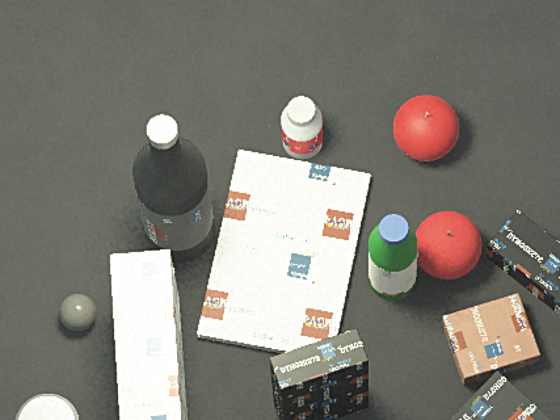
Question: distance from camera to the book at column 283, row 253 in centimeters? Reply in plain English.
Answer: Roughly 313 cm from the viewpoint.

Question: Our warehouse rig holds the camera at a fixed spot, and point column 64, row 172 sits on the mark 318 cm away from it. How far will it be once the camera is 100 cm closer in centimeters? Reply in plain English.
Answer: That would be 218 cm.

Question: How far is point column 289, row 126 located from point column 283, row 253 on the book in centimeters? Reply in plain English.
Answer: I get 14 cm.

